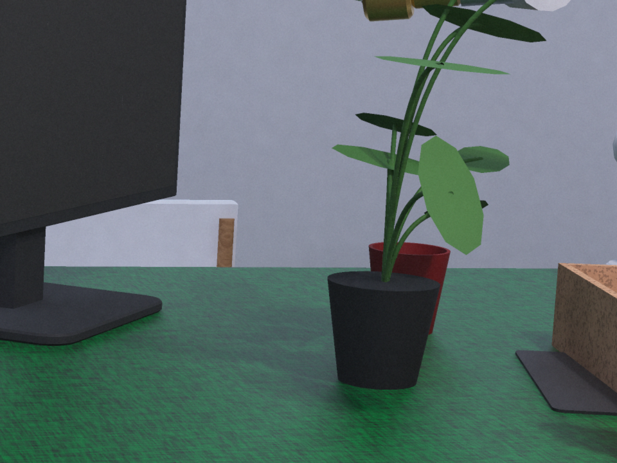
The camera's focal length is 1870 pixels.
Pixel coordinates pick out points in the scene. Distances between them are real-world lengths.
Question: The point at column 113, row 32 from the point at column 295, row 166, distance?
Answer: 2.7 metres

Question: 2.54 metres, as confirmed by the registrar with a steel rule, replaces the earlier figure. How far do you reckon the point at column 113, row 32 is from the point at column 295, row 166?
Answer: 2.54 metres

